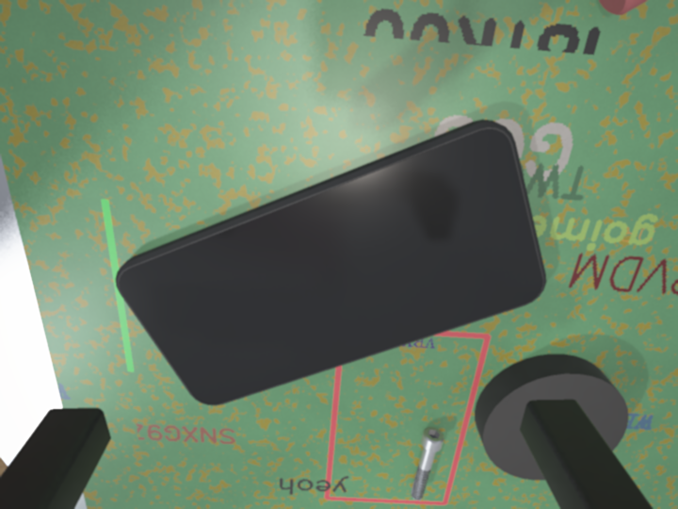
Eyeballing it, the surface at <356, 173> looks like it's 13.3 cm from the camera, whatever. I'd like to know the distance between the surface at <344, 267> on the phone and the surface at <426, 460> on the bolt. About 10.4 cm.
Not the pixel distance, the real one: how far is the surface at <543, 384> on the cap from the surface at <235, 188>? Roughly 13.9 cm.
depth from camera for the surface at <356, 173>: 14.4 cm from the camera.
